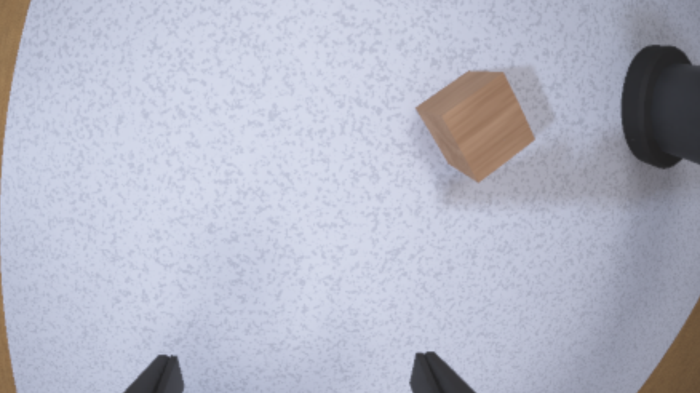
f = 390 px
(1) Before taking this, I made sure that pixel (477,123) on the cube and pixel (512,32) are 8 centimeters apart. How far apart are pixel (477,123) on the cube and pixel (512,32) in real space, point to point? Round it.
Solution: The answer is 8 centimeters.
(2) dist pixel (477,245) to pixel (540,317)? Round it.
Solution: It comes to 11 centimeters.
